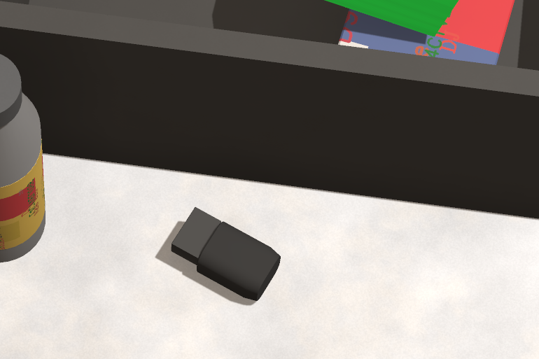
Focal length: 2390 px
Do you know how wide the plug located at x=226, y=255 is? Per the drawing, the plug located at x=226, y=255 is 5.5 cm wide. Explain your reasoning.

True size = 5.5 cm, as given
Answer: 5.5 cm
